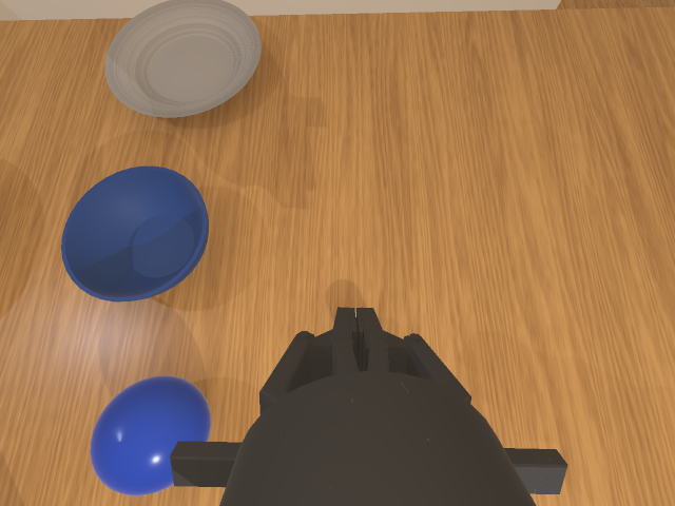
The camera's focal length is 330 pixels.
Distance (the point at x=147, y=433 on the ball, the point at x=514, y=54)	44.7 centimetres
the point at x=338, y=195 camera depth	29.4 centimetres
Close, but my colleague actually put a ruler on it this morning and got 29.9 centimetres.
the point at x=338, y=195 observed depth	29.9 centimetres
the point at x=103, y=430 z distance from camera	18.7 centimetres
